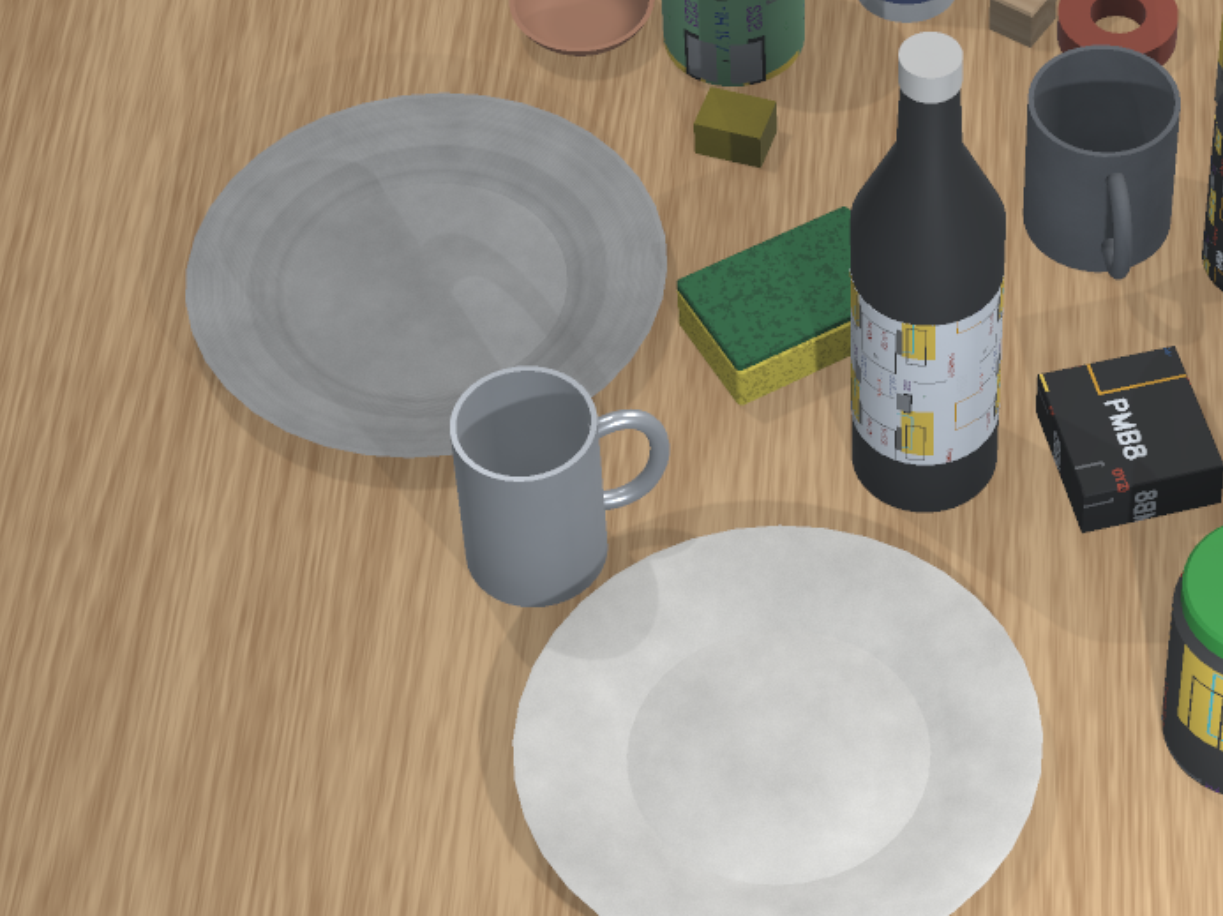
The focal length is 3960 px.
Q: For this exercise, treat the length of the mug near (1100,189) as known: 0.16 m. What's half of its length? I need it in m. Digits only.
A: 0.08
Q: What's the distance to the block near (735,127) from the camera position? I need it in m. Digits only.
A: 2.89
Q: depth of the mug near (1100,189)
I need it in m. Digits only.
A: 2.78
